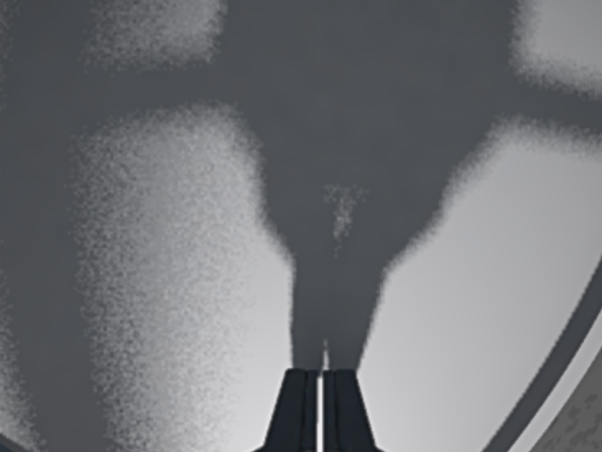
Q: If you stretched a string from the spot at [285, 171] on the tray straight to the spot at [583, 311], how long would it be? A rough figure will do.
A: Approximately 0.08 meters.
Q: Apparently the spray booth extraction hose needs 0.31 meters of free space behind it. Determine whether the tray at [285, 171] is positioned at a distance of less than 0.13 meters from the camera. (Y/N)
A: Y.
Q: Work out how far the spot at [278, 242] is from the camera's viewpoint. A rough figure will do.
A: Approximately 0.08 meters.
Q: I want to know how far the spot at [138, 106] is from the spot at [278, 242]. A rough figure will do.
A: Approximately 0.04 meters.
